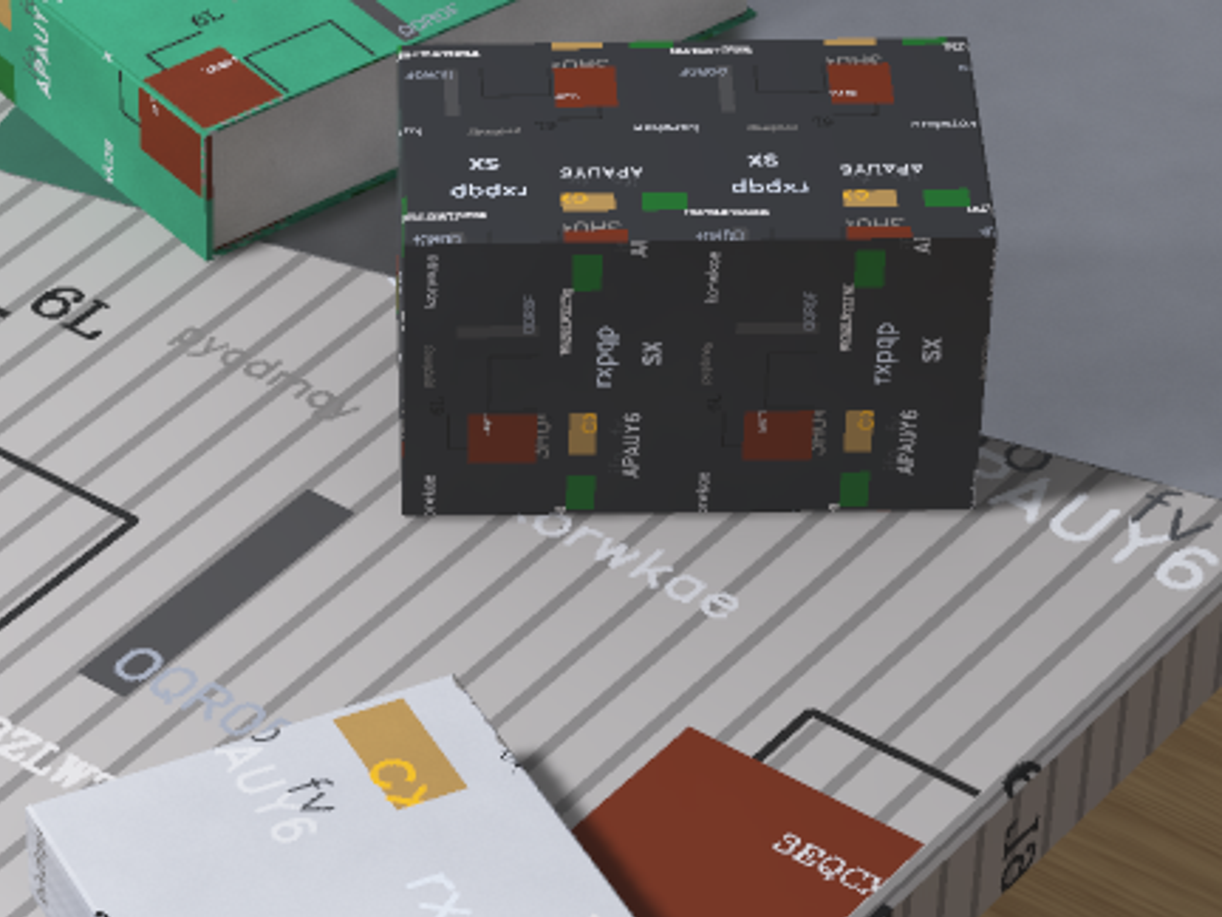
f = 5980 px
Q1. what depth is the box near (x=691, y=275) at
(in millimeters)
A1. ~1180 millimeters

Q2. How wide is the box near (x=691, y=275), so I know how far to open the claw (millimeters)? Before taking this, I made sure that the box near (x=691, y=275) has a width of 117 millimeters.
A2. 117 millimeters

